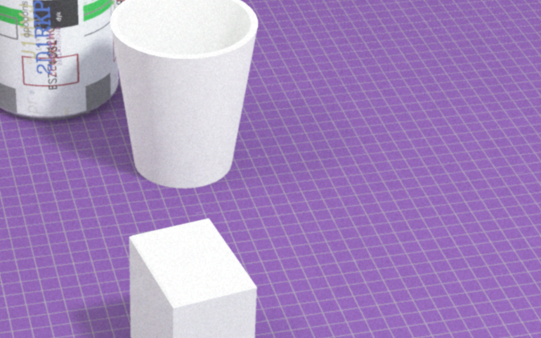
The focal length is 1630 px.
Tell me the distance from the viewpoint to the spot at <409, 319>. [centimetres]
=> 75
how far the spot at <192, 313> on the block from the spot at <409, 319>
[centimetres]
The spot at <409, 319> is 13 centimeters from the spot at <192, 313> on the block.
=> 13
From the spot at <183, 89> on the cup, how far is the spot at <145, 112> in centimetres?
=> 3
